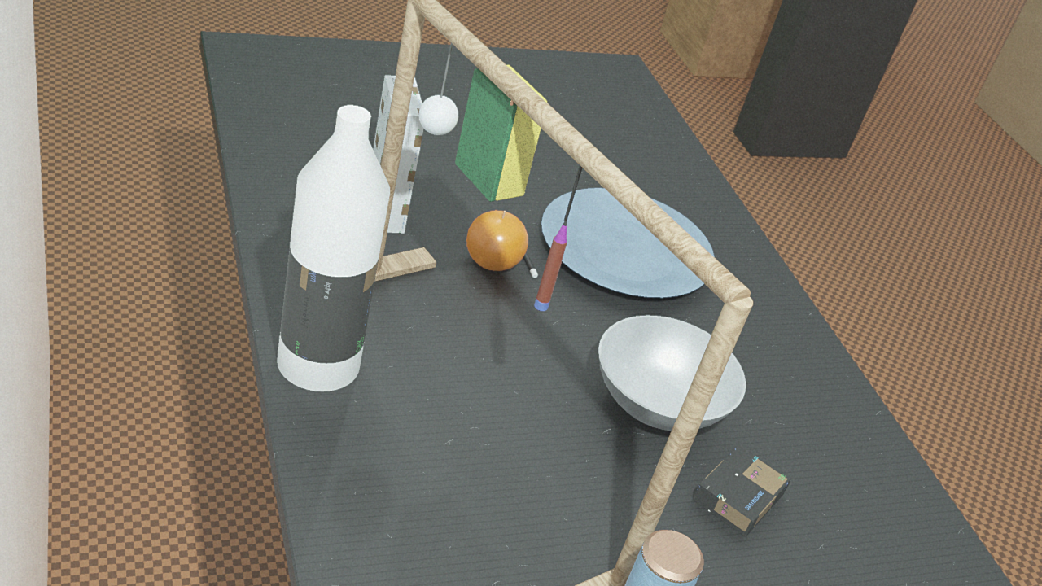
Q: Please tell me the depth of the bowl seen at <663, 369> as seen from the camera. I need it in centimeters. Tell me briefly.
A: 135.4 cm, roughly.
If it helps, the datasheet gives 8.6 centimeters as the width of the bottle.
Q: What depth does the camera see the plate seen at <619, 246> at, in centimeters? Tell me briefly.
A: It's 154.4 cm away.
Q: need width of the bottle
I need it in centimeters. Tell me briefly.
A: 8.6 cm
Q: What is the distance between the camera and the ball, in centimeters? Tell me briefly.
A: The depth is 117.2 cm.
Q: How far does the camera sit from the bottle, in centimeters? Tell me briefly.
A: 111.6 cm from the camera.
